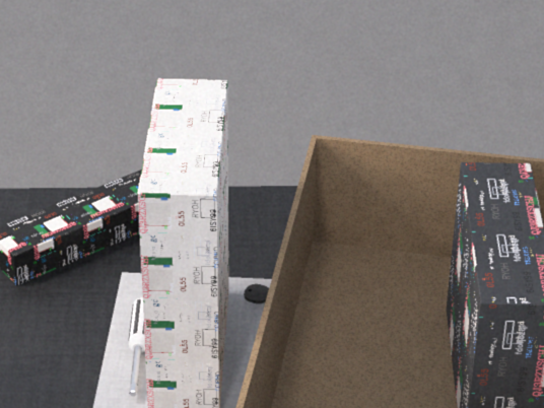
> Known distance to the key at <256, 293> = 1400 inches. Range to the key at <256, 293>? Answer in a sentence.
1400 inches can't be right. It looks like about 54.2 inches.
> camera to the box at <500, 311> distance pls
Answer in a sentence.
The box at <500, 311> sits about 44.3 inches away.
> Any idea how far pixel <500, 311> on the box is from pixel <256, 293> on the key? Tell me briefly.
roughly 12.2 inches
